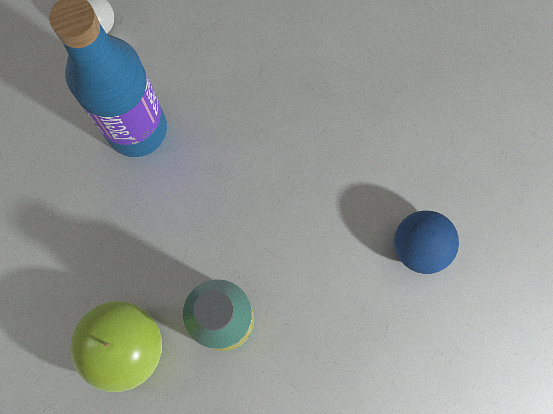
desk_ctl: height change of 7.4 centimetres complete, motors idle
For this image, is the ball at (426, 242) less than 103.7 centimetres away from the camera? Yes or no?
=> Yes
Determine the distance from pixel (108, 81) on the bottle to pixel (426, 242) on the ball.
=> 29.3 centimetres
